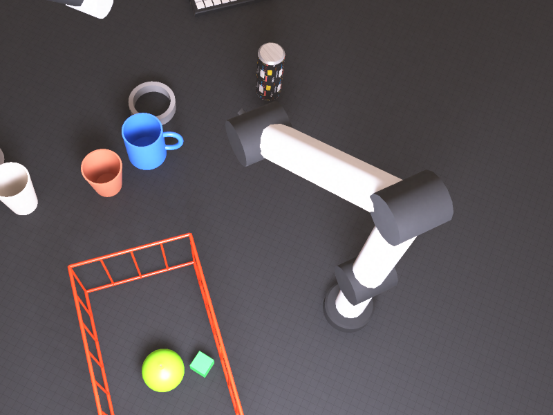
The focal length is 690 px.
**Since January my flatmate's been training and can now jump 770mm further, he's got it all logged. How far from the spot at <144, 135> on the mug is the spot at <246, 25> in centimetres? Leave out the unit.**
35.3

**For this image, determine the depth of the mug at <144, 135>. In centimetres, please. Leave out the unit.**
139.4

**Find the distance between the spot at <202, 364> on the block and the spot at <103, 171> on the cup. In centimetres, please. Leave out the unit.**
43

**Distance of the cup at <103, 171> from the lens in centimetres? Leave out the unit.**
135.3

